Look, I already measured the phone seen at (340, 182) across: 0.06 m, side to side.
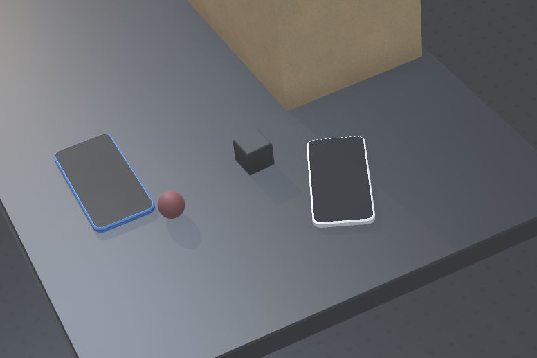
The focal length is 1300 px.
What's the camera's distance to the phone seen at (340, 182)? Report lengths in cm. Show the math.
True span = 6.0 cm (from the question)
Endpoints: (309, 184), (369, 179)
Apparent span = √((369 - 309)² + (184 - 179)²) = 60 px
Distance from the camera = focal length · true span / apparent span = 1300 · 6.0 / 60 = 130.0 cm
